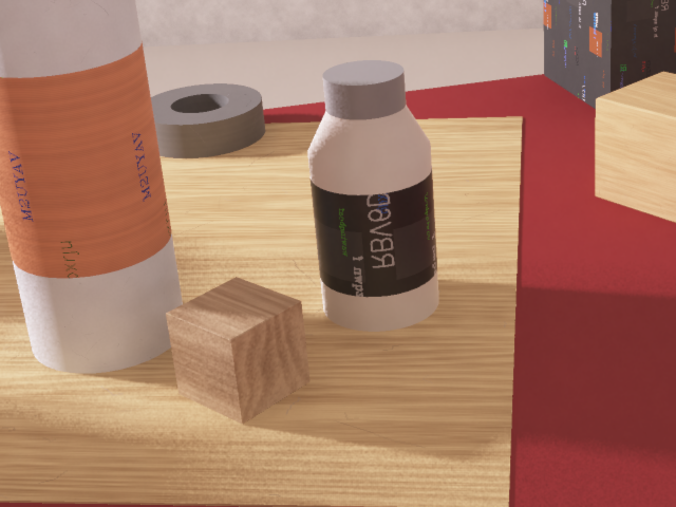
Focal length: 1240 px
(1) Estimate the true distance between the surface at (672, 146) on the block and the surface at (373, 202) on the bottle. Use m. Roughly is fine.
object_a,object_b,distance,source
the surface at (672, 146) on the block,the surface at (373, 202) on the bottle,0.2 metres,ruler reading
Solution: 0.2 metres
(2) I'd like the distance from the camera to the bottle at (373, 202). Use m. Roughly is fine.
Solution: 0.59 metres
